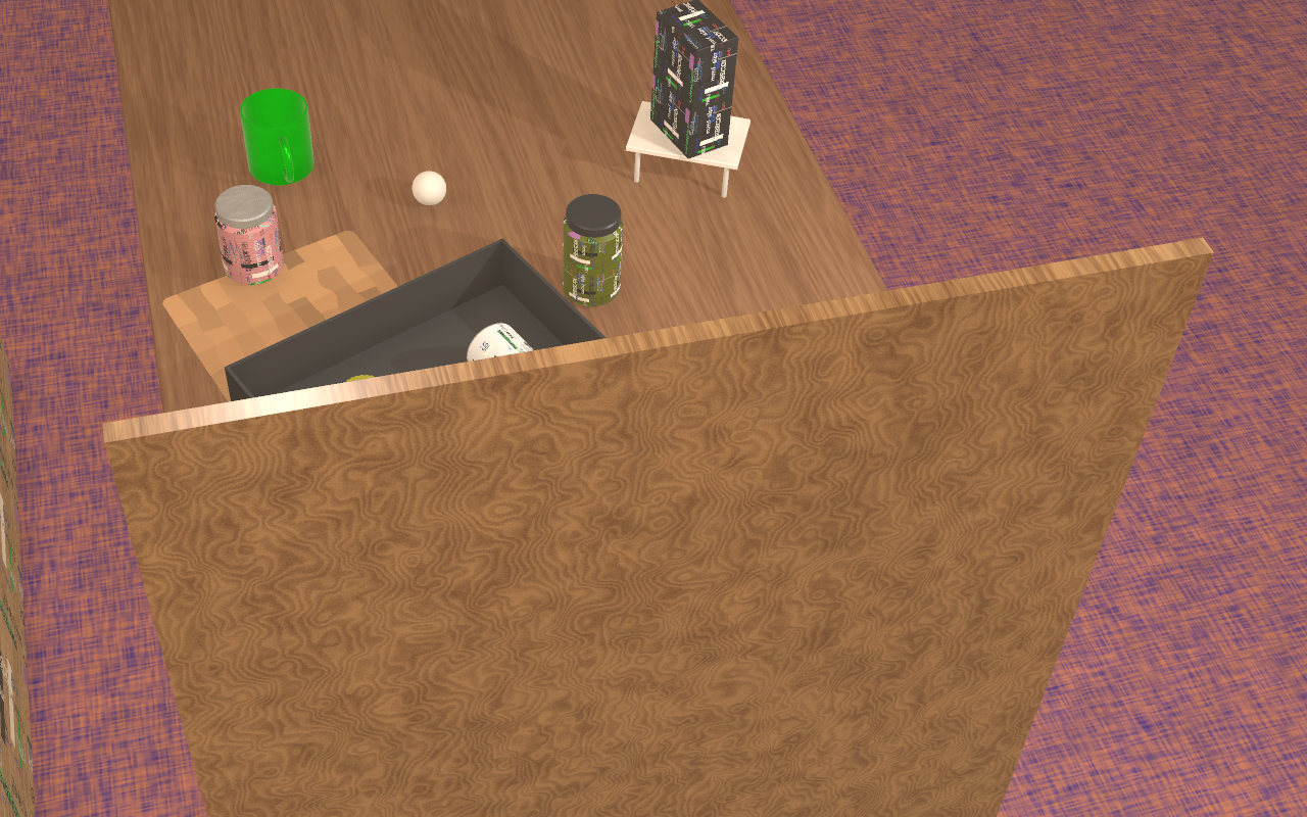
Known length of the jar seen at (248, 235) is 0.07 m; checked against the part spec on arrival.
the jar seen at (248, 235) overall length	0.07 m
